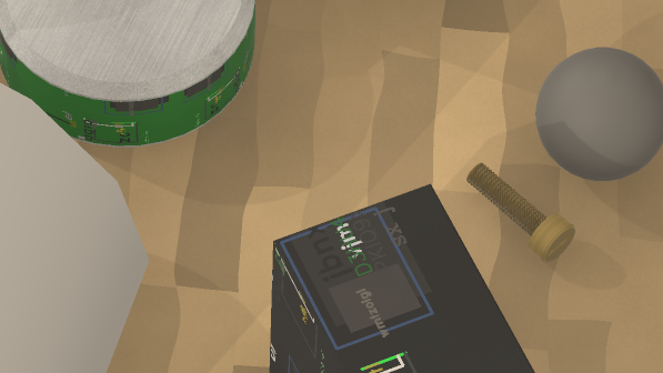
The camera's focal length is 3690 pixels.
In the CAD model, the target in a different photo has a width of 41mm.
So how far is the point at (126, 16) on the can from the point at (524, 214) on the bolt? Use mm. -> Estimated: 143 millimetres.
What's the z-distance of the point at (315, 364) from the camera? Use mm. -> That's 1088 millimetres.
